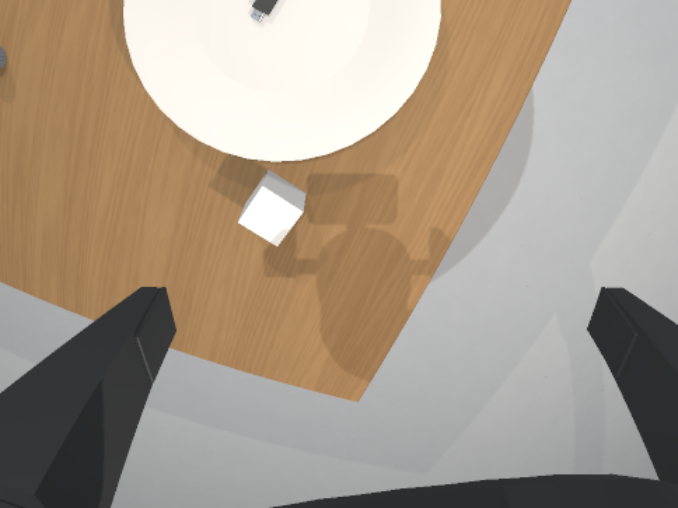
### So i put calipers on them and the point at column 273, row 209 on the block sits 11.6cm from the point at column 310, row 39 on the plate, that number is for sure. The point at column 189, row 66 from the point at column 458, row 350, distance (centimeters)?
Straight line: 101.6cm.

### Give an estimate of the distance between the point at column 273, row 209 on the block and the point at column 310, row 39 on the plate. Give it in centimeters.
I'll go with the given 11.6cm.

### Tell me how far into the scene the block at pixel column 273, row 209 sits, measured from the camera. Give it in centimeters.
30.9cm.

